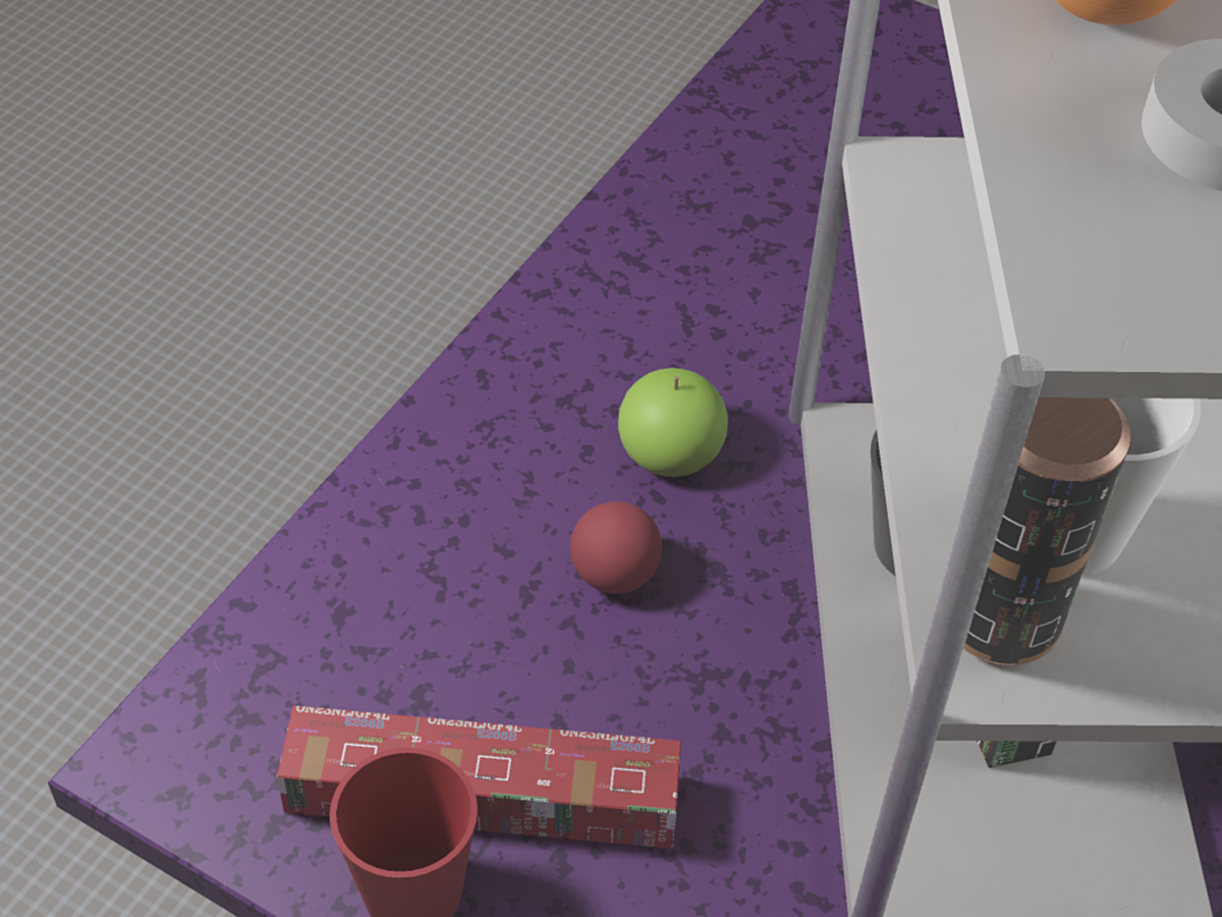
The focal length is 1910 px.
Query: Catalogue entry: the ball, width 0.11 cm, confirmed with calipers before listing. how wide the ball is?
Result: 0.11 cm can't be right. It looks like about 5.2 cm.
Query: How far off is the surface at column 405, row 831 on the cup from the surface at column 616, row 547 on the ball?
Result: 20.3 cm.
